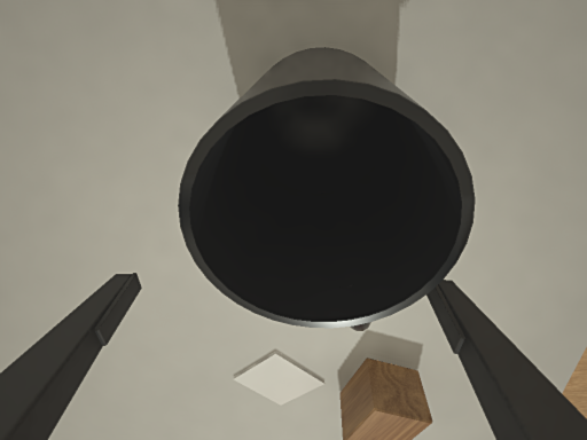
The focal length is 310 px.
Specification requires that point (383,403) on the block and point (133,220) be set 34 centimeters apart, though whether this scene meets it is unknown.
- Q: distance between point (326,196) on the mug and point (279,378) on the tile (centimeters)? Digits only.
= 20.3
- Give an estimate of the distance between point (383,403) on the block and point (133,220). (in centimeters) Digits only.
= 22.9
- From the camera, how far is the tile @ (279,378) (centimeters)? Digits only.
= 29
